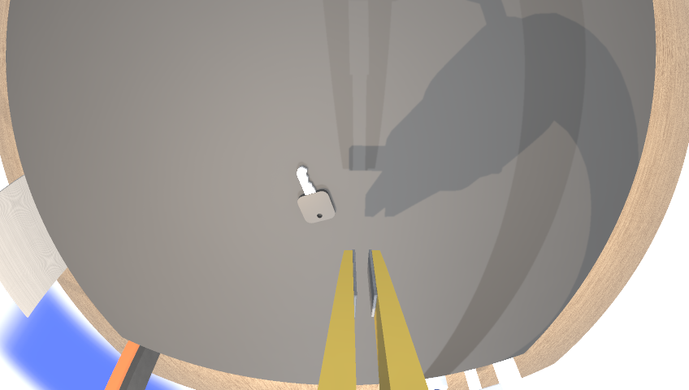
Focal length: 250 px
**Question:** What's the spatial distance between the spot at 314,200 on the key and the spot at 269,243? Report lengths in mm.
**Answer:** 60mm

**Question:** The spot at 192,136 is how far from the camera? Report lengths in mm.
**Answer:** 154mm

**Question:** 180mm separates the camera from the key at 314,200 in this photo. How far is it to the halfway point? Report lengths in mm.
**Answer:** 90mm

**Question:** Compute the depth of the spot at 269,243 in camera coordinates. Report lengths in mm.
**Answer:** 204mm

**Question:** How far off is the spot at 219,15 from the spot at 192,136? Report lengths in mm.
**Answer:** 89mm

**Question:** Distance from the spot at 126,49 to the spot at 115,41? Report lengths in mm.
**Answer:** 19mm

